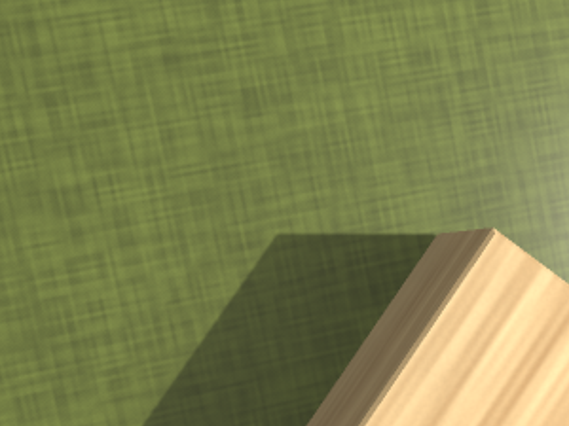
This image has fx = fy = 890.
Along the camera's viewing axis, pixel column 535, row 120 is 218 mm out.
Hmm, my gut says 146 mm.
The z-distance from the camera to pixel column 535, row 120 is 218 mm.
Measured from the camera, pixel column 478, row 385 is 169 mm away.
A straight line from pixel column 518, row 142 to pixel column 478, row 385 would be 74 mm long.
